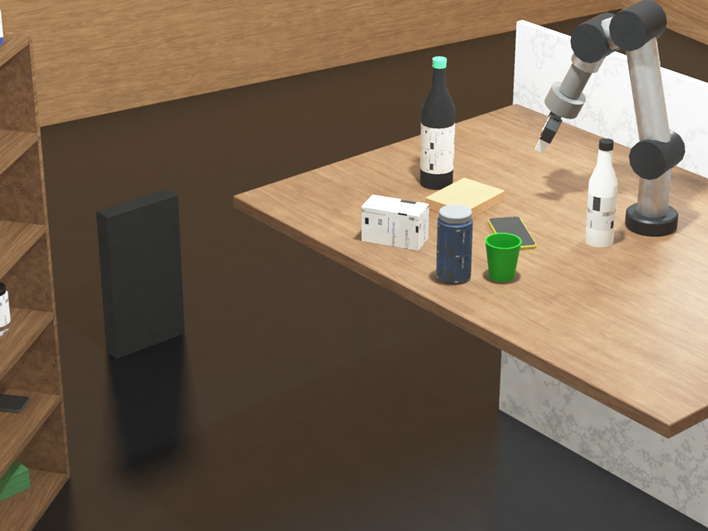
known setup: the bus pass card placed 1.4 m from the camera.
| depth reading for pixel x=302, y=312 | 5.3 m |
